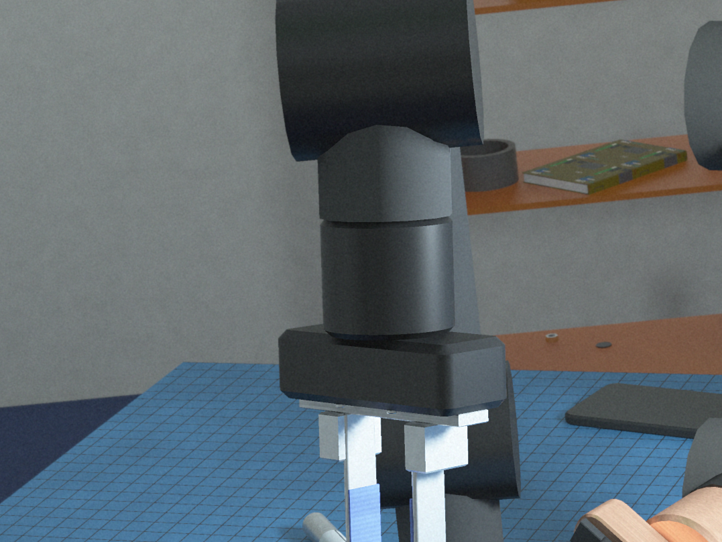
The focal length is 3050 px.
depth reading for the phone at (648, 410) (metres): 2.3
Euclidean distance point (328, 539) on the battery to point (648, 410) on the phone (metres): 0.3
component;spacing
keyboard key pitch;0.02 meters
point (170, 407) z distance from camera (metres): 2.4
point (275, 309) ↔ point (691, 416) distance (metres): 2.9
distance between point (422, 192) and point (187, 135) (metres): 3.7
